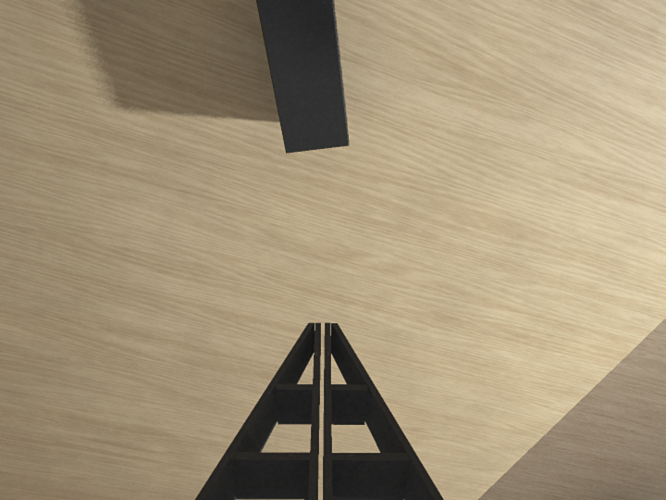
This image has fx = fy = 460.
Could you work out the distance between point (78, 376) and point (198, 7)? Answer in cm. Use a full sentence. The segment joining point (78, 376) and point (198, 7) has a length of 35.5 centimetres.
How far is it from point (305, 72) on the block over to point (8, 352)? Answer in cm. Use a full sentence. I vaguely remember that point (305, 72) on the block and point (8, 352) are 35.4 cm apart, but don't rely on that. The Euclidean distance from point (305, 72) on the block to point (8, 352) measures 38.5 centimetres.
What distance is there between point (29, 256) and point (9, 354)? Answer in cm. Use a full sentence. The direct distance between point (29, 256) and point (9, 354) works out to 12.4 centimetres.
